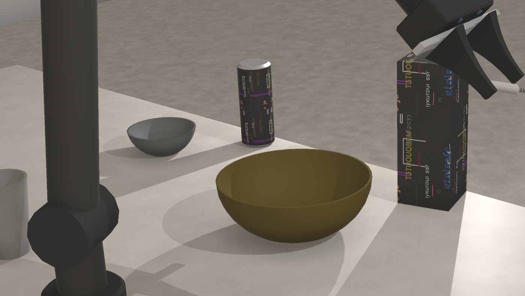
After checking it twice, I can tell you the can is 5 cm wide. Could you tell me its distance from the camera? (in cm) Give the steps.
Real size = 5.0 cm (from the question)
Endpoints: (239, 103), (272, 102)
Apparent size = √((272 - 239)² + (103 - 102)²) = 33 px
Focal length ≈ 940 px
Distance = focal length × real size / apparent size = 940 × 5.0 / 33 = 142.4 cm
